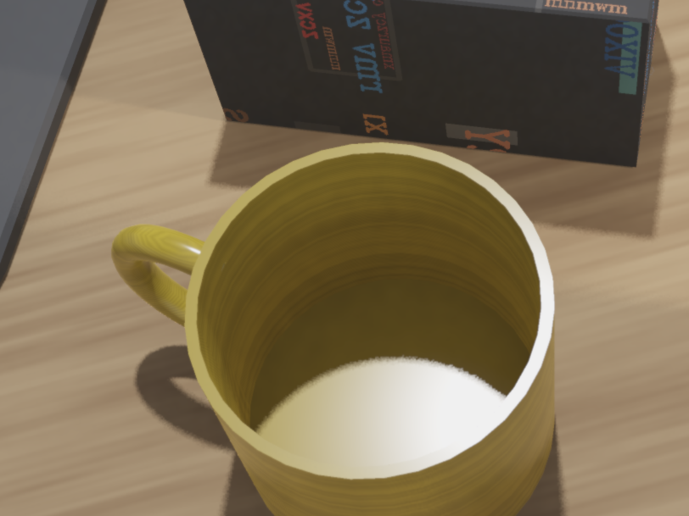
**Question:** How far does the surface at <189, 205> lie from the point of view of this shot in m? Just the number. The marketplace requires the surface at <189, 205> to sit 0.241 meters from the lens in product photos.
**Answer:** 0.492

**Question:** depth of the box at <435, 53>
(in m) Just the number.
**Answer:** 0.444

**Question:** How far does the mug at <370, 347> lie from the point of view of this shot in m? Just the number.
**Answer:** 0.458

